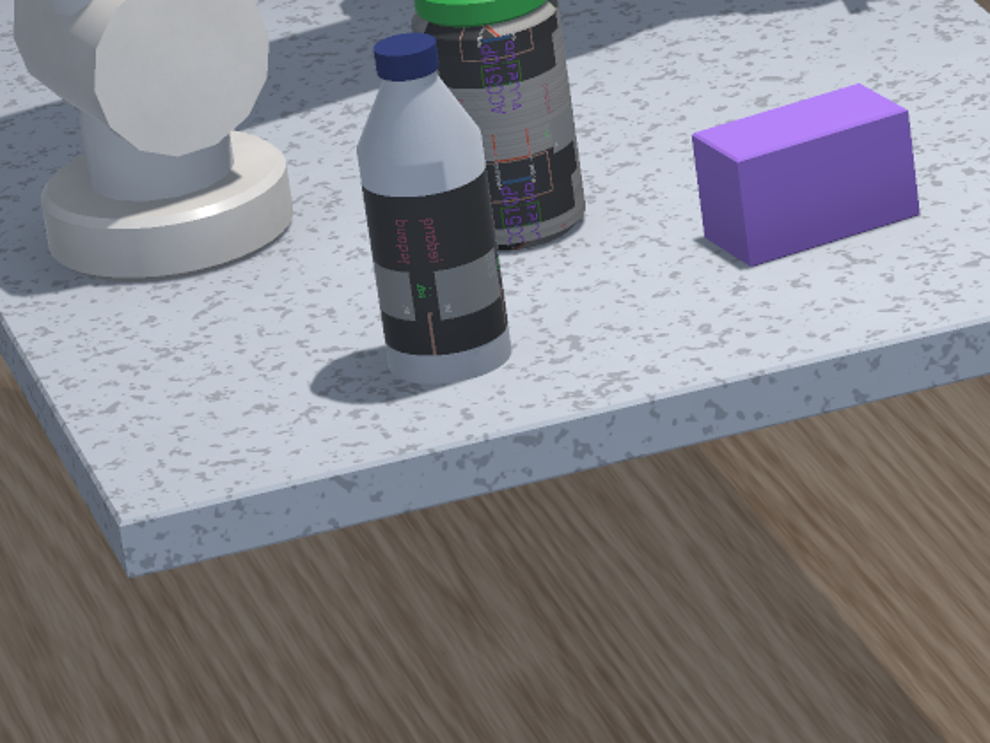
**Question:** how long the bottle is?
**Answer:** 0.6 feet.

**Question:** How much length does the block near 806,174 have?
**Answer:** 0.4 feet.

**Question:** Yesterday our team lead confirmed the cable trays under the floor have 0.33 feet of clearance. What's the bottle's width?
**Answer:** 0.2 feet.

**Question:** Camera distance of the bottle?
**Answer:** 9.3 feet.

